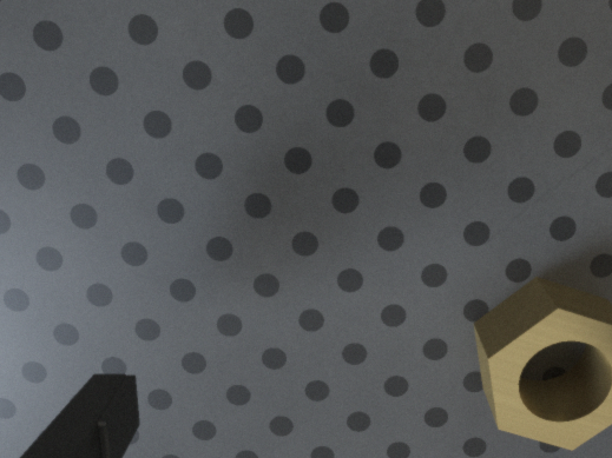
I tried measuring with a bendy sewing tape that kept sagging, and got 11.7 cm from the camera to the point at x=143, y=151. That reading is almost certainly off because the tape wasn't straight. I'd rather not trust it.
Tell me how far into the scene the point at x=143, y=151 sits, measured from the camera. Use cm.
12.1 cm
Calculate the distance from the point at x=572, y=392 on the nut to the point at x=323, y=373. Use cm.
4.8 cm
